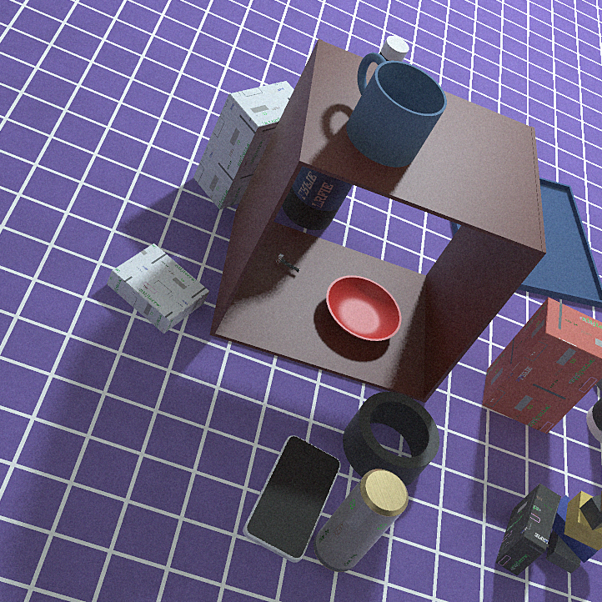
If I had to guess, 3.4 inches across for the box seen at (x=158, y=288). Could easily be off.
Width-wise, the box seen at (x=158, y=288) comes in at 3.8 inches.
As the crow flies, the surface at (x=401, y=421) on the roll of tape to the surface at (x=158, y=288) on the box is 13 inches.
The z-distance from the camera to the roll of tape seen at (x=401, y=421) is 49.8 inches.
